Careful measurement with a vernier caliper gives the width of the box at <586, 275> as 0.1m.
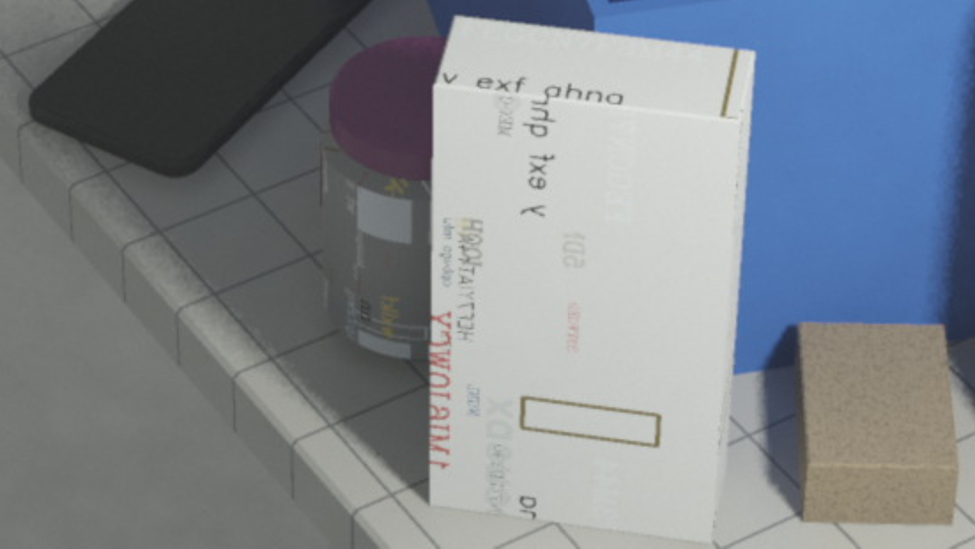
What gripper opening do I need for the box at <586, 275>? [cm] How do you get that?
Real size ~ 10.0 cm (your figure)
So the width is 10.0 cm.
